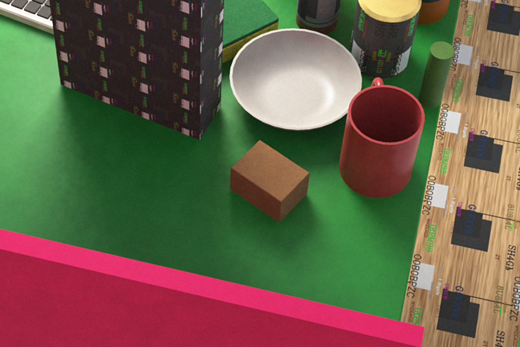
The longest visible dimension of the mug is 13 cm.
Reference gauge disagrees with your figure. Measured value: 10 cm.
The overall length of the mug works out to 10 cm.
